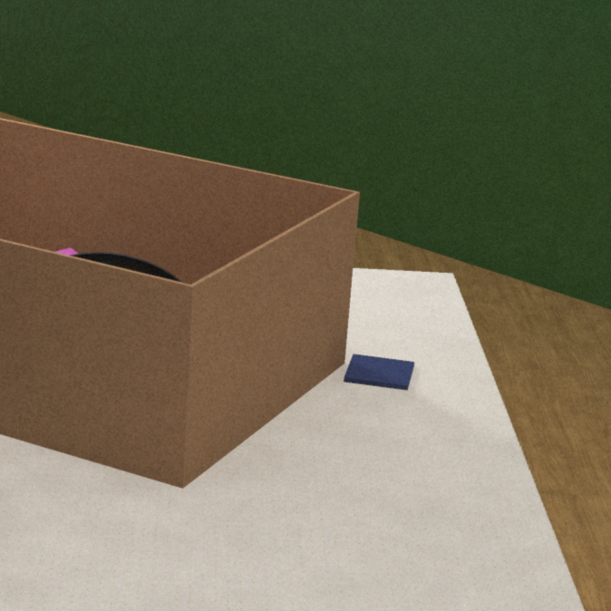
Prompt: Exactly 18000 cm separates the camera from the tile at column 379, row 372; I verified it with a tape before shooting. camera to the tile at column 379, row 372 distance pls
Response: 18000 cm can't be right. It looks like about 195 cm.

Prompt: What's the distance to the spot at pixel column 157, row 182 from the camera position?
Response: Roughly 202 cm.

